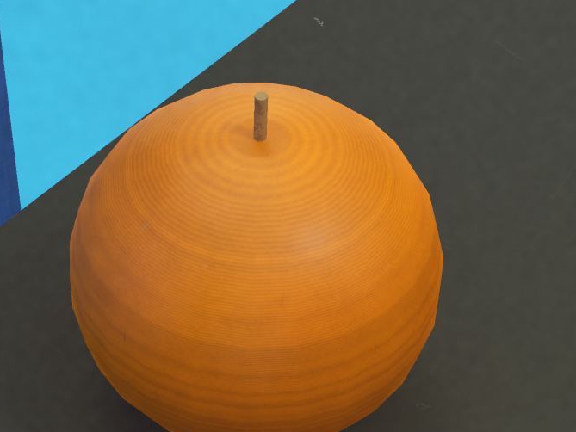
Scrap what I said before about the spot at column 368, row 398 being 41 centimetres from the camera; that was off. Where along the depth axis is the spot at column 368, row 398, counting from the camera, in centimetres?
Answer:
29.9 centimetres
